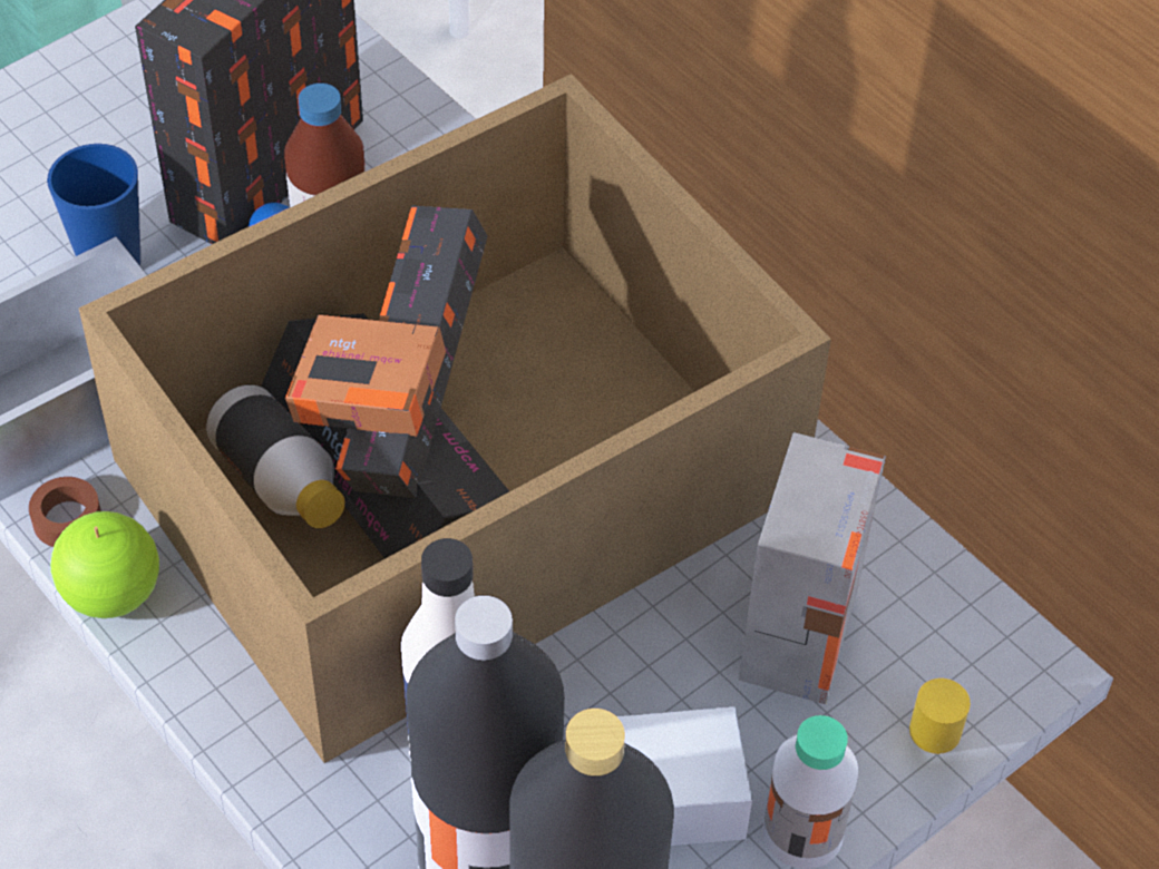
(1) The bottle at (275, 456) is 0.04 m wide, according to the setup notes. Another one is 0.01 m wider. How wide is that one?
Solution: 0.05 m.
